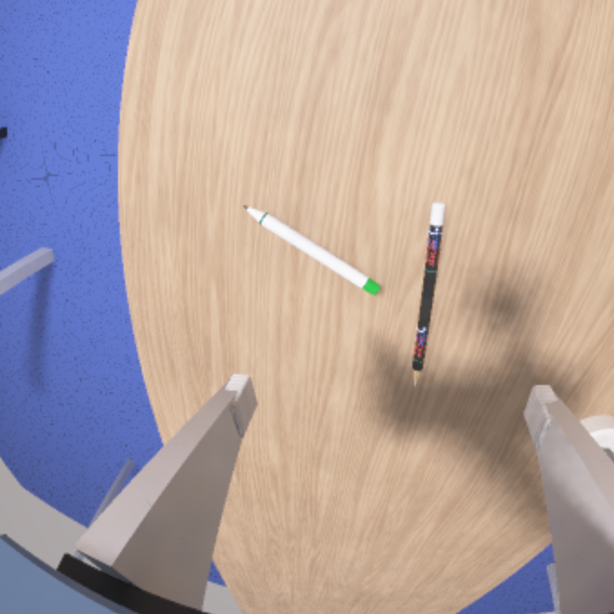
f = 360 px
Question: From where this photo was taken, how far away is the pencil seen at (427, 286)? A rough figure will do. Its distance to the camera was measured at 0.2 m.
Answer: It's 0.2 m.

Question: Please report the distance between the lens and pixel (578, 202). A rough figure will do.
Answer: The depth is 0.16 m.

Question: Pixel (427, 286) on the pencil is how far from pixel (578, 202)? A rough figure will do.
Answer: I get 0.11 m.

